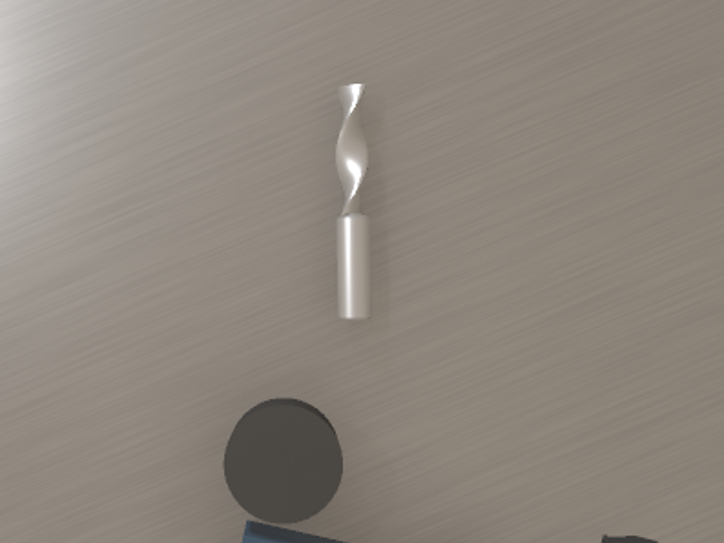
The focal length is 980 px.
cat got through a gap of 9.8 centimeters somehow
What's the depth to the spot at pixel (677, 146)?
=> The range from the camera to the spot at pixel (677, 146) is 38 centimeters.
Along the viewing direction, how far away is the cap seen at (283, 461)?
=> In camera coordinates, the cap seen at (283, 461) has a depth of 34.2 centimeters.
